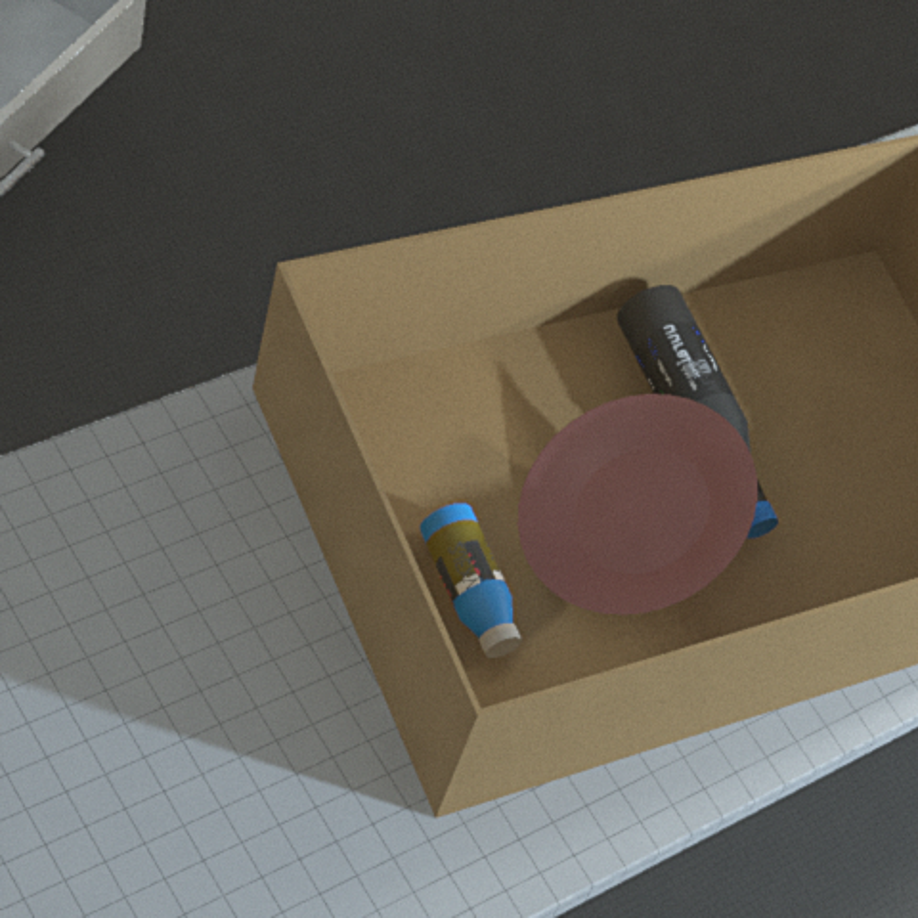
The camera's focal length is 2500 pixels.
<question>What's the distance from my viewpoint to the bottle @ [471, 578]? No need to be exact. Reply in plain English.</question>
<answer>The depth of the bottle @ [471, 578] is 1.9 m.</answer>
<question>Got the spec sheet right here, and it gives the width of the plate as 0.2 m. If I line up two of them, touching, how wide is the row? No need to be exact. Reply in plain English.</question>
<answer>That would be 0.4 m.</answer>
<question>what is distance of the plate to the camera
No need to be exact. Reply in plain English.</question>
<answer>The depth of the plate is 2.1 m.</answer>
